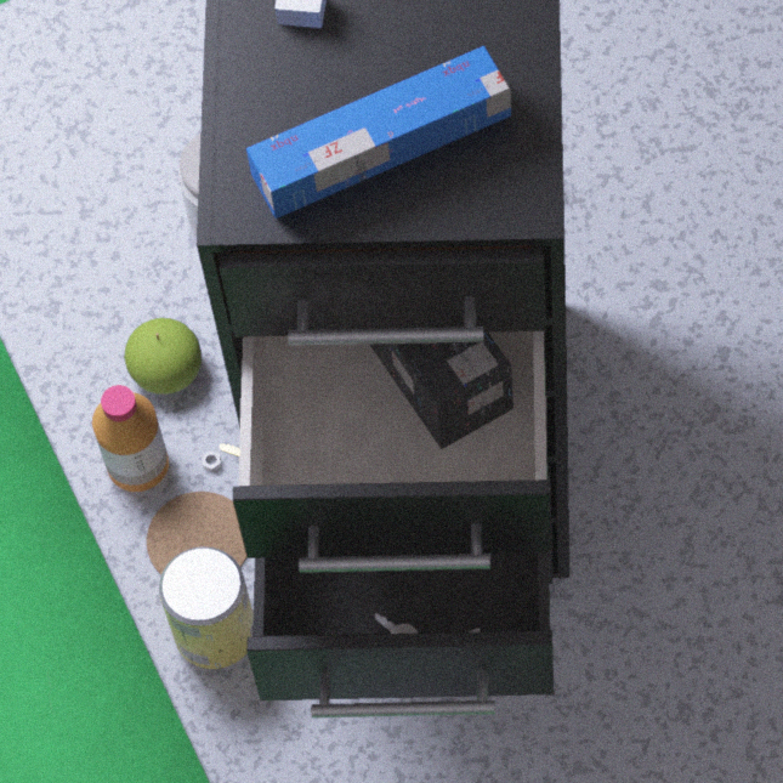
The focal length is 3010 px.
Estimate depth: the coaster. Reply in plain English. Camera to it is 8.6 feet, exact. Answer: 8.6 feet from the camera.
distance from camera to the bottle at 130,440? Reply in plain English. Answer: The depth is 8.4 feet.
